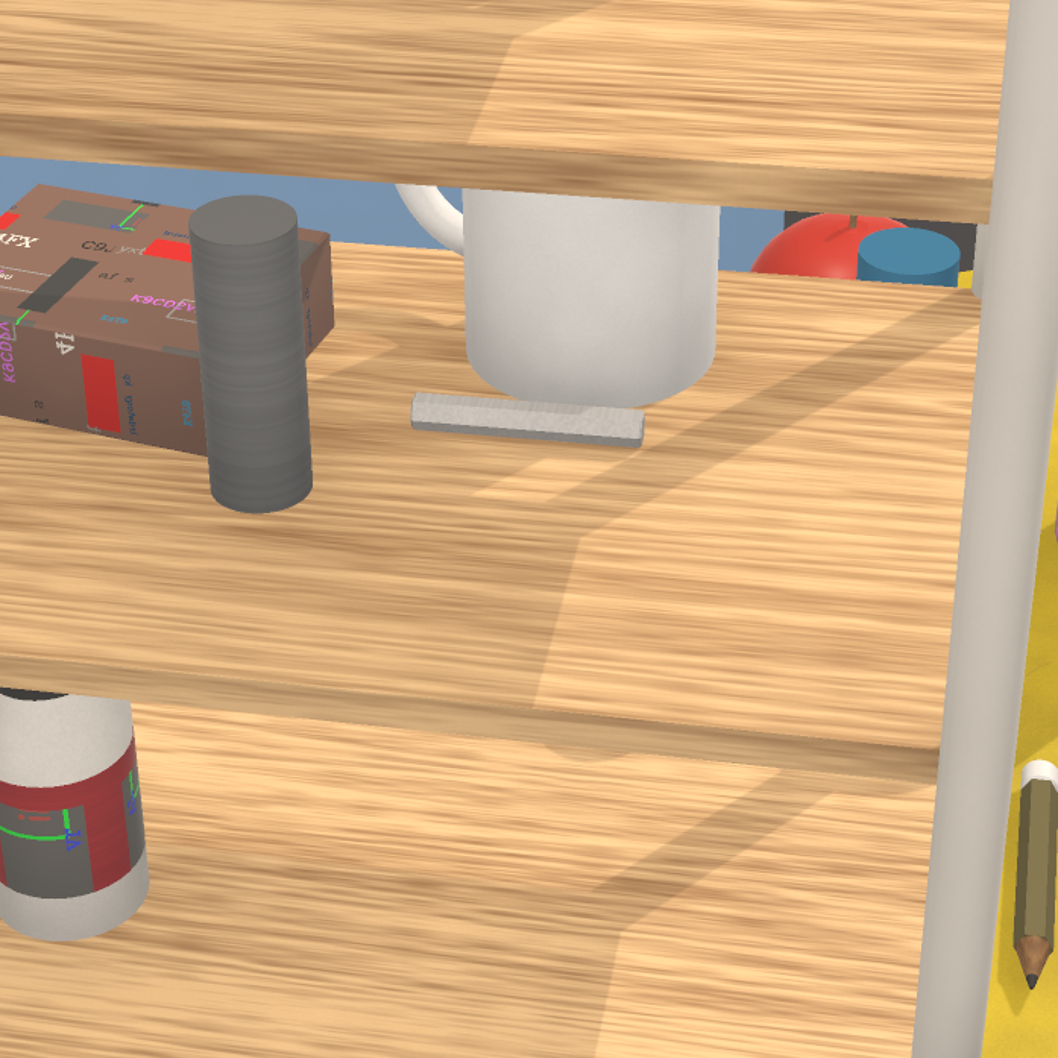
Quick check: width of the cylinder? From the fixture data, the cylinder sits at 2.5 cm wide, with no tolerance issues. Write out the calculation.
True size = 2.5 cm (your figure)
No estimate is needed, so the answer is 2.5 cm.
